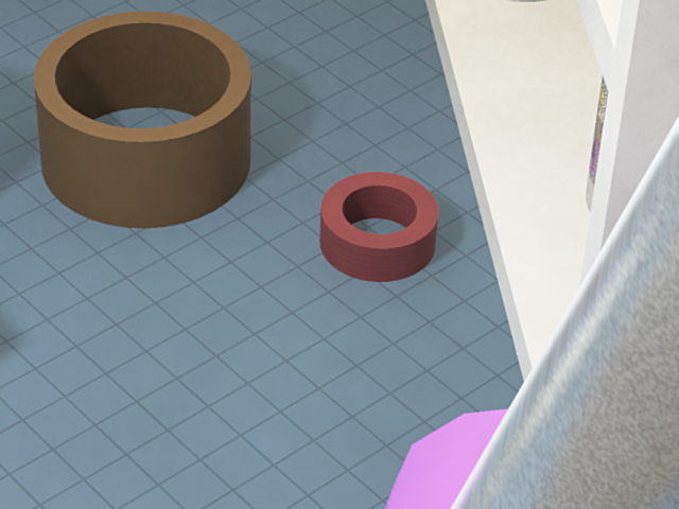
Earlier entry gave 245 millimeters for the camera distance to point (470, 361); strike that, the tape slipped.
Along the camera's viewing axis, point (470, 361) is 849 millimeters out.
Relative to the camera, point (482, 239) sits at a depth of 905 millimeters.
